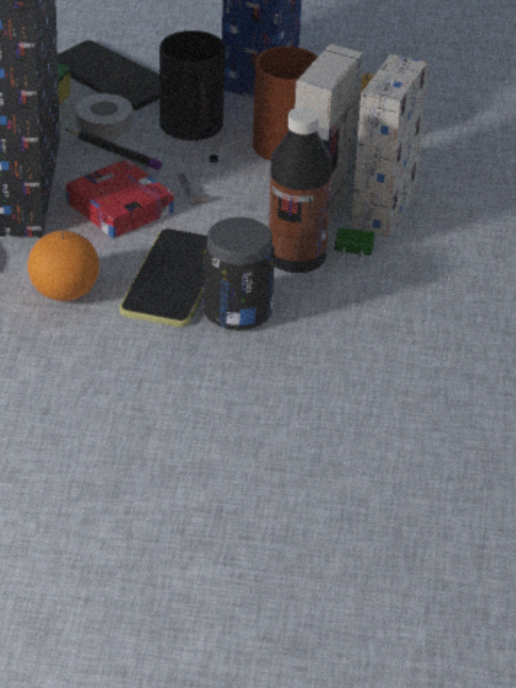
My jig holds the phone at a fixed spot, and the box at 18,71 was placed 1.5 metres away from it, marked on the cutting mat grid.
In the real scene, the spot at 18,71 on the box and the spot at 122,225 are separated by 0.16 metres, point to point.
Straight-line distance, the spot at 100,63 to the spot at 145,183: 0.21 metres.
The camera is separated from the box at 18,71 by 1.5 metres.
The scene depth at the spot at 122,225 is 1.59 metres.
